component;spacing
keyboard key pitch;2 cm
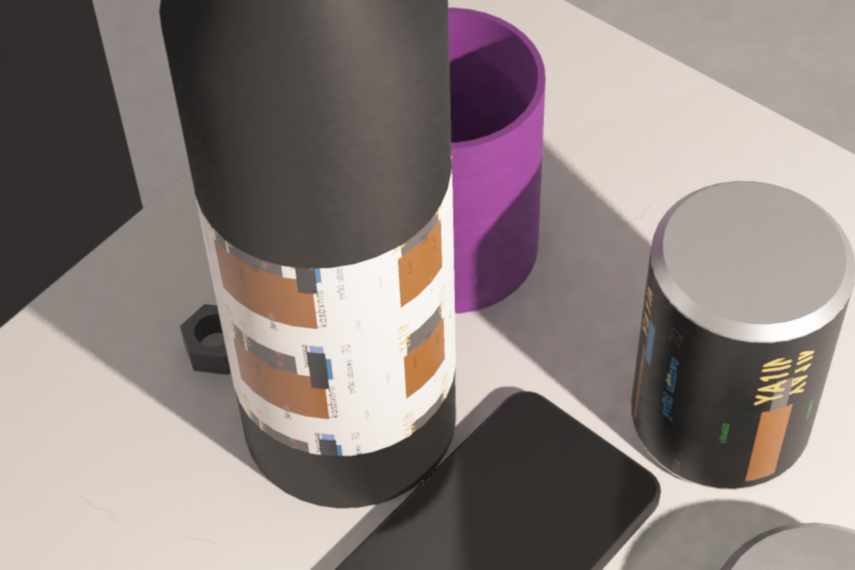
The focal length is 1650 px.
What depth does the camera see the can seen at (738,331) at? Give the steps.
True span ≈ 7.1 cm
Edge pixels: (643, 308), (830, 362)
Span in the image = sqrt((830 - 643)^2 + (362 - 308)^2) = 195 px
Distance from the camera = focal length * true span / span in the image = 1650 * 7.1 / 195 = 60.1 cm
